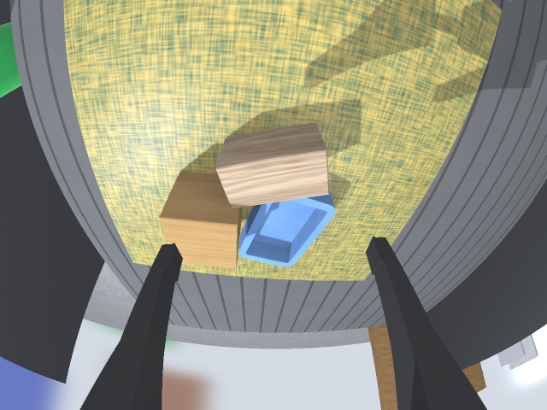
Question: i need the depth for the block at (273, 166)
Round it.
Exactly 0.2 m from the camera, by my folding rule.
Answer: 0.2 m

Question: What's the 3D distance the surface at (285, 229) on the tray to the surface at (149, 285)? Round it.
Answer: 0.24 m

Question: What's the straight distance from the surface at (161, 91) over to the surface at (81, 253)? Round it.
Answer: 0.79 m

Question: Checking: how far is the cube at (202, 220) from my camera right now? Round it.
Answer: 0.22 m

